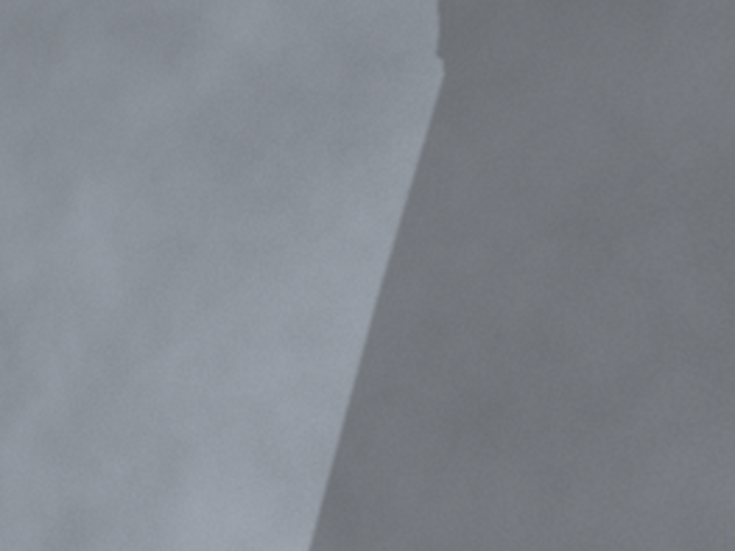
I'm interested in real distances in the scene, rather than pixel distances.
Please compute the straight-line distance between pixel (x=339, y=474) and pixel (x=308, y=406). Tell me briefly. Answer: Between pixel (x=339, y=474) and pixel (x=308, y=406), the distance is 17 millimeters.
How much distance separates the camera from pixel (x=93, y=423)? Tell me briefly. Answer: The distance from the camera to pixel (x=93, y=423) is 187 millimeters.
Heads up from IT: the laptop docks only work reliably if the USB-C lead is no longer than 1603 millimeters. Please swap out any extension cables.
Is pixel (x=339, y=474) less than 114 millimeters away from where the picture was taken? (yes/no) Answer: No.
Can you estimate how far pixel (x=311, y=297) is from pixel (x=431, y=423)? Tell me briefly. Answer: The 3D distance between pixel (x=431, y=423) and pixel (x=311, y=297) comes to 42 millimeters.
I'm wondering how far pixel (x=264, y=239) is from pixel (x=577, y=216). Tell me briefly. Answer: As the crow flies, pixel (x=577, y=216) to pixel (x=264, y=239) is 73 millimeters.
